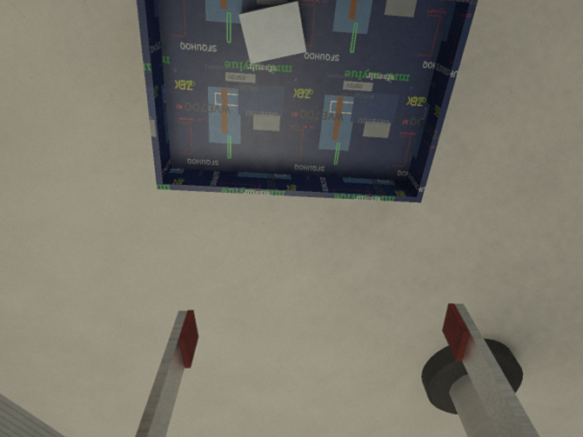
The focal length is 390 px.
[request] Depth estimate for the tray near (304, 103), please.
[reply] Approximately 0.241m.
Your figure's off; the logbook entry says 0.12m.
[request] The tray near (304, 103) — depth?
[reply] 0.12m.
